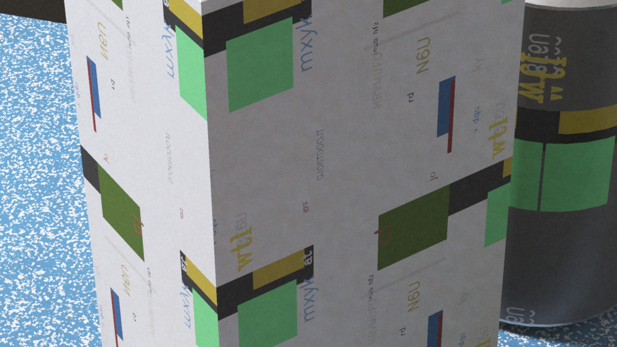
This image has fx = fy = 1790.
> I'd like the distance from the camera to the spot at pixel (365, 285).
43.4 centimetres
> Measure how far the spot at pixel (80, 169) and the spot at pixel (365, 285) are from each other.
19.8 centimetres
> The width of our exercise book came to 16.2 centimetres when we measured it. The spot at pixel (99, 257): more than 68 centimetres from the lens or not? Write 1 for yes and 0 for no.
0
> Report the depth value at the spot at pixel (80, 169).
60.7 centimetres
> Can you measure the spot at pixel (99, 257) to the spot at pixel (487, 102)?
11.1 centimetres
